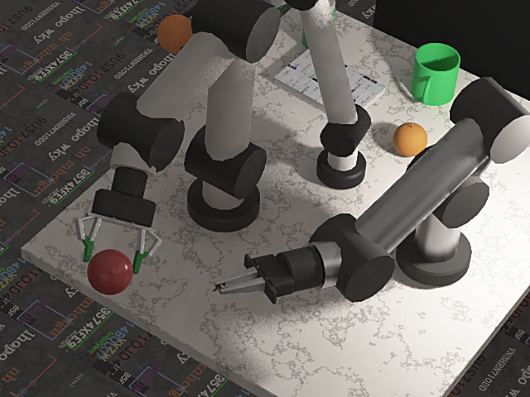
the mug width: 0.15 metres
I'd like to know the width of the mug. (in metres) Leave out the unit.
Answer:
0.15
